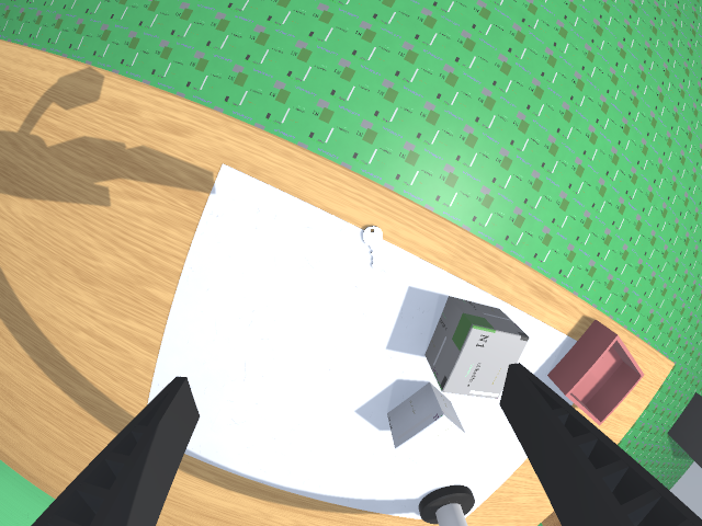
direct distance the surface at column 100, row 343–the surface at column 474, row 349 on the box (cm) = 42.5
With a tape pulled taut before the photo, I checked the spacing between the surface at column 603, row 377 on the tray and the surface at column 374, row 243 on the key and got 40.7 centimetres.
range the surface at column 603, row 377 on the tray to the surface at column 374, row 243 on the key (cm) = 40.7
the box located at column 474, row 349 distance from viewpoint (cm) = 29.4
